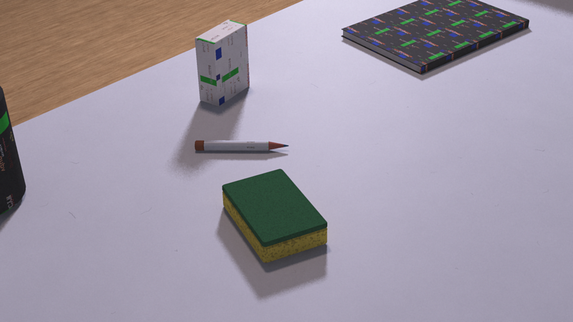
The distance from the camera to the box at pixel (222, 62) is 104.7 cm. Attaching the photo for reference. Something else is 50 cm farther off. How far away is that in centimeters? 154.7 cm
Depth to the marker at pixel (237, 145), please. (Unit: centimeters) 97.4 cm
